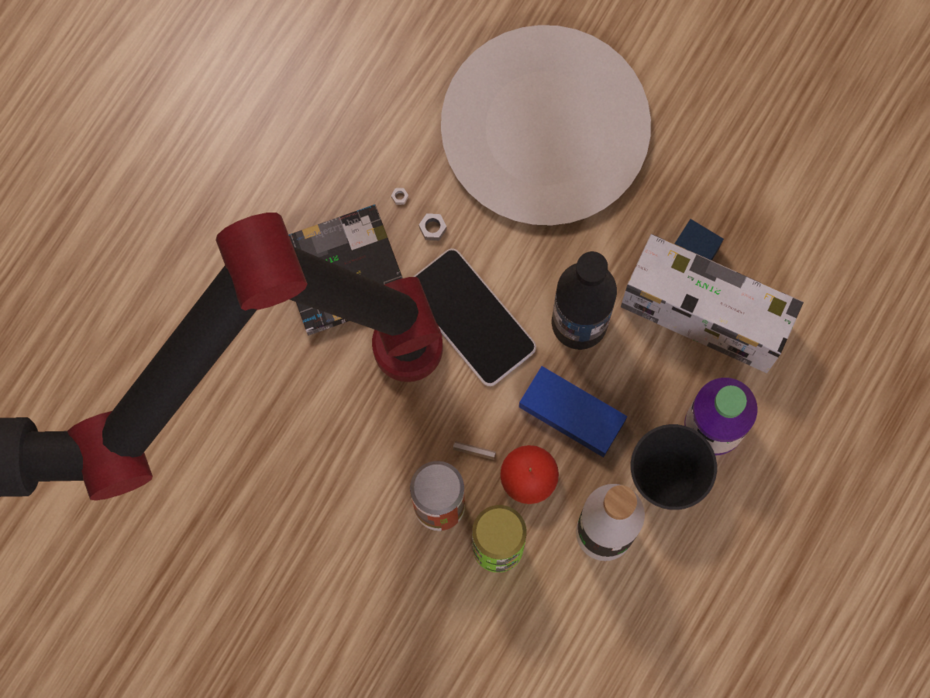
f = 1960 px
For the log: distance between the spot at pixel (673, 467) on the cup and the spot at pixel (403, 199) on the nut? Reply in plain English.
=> The direct distance between the spot at pixel (673, 467) on the cup and the spot at pixel (403, 199) on the nut works out to 0.41 meters.
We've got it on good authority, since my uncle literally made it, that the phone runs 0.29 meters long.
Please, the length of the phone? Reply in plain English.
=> The true length of the phone, not its pixel size, is 0.29 meters.
